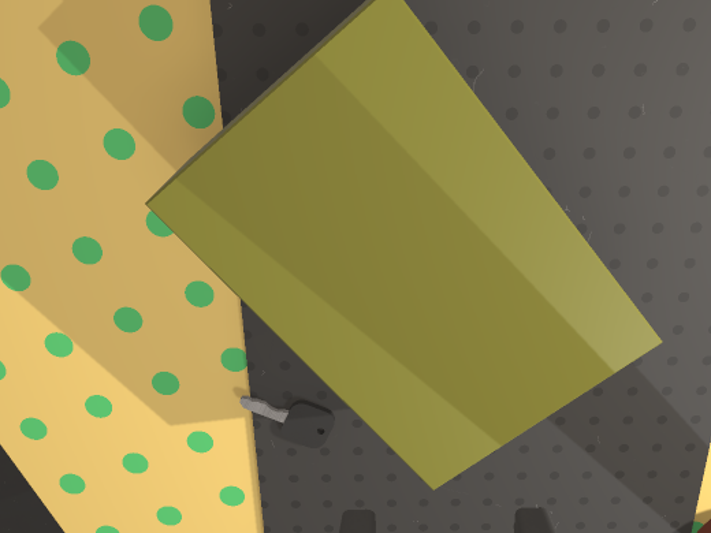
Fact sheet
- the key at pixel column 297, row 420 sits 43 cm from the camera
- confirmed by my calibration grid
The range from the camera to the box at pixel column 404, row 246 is 30 cm.
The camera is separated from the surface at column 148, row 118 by 37 cm.
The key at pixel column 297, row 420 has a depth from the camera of 43 cm.
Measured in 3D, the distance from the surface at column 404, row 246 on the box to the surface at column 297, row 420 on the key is 17 cm.
